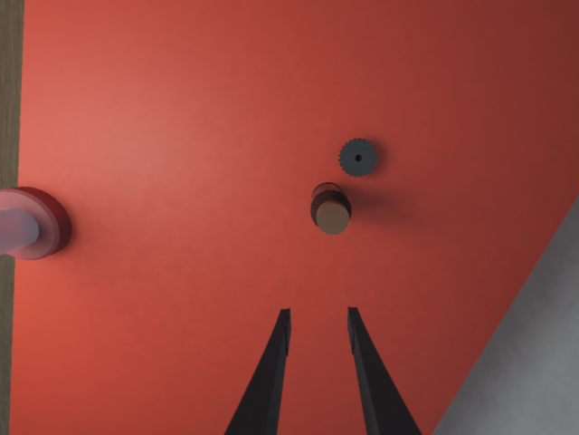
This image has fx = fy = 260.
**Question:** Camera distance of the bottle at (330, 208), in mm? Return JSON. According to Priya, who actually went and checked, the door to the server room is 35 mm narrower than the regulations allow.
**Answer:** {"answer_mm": 236}

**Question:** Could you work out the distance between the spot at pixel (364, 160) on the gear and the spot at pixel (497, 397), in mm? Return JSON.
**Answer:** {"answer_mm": 651}

